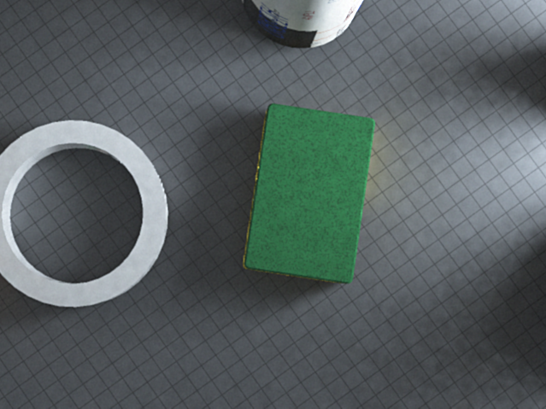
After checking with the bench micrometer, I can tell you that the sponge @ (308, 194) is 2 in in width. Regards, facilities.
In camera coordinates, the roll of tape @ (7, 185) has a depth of 22 in.
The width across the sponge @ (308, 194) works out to 2 in.
